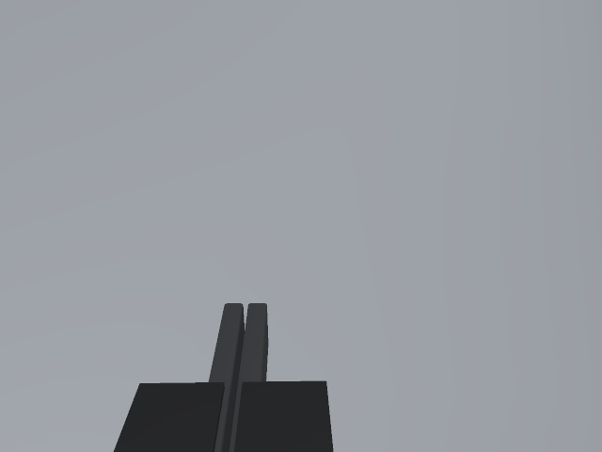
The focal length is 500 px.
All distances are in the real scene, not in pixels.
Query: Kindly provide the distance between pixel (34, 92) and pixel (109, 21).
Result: 0.033 m
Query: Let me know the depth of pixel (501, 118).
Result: 0.159 m
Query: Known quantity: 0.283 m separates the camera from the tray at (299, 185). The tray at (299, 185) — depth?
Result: 0.283 m
